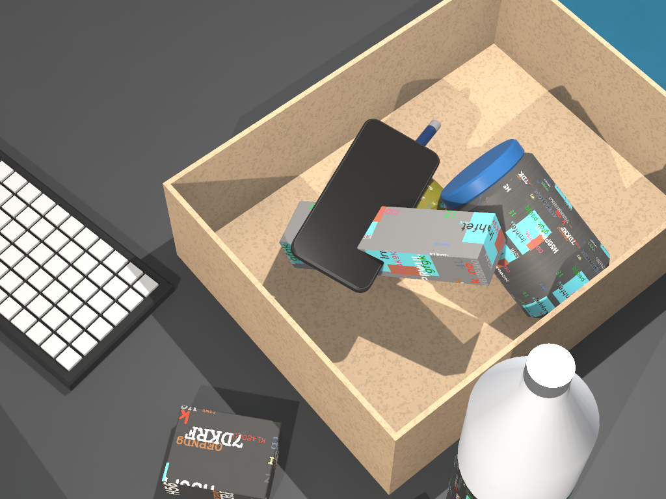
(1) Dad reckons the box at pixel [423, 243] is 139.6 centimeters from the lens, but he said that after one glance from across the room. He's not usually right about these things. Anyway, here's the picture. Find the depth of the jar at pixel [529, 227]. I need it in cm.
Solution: 107.6
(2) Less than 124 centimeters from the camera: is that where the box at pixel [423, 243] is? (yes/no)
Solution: yes
